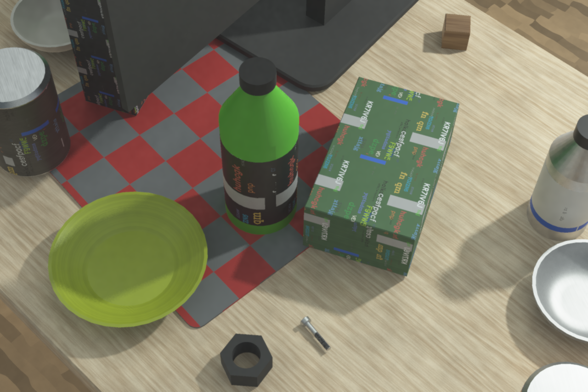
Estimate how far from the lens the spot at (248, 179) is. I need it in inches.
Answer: 32.2 inches.
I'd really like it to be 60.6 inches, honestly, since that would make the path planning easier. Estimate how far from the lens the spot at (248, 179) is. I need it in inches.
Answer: 32.2 inches.
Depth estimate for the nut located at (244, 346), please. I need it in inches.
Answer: 32 inches.
